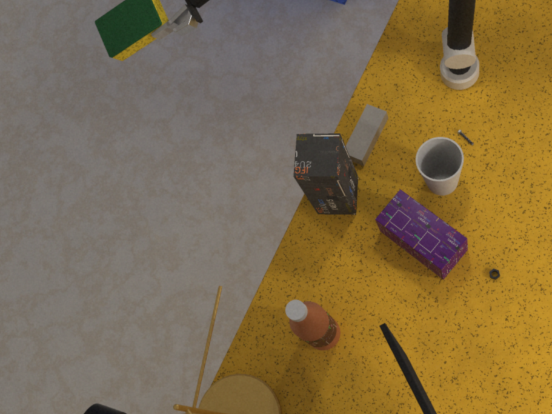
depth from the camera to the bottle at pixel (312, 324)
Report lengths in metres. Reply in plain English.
About 1.24 m.
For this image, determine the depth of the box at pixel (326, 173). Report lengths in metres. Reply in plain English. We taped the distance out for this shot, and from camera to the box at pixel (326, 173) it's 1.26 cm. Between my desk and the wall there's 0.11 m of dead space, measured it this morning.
That 1.26 cm doesn't fit this picture. I'd estimate 1.26 m.
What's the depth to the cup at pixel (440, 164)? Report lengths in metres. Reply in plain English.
I'd estimate 1.43 m.
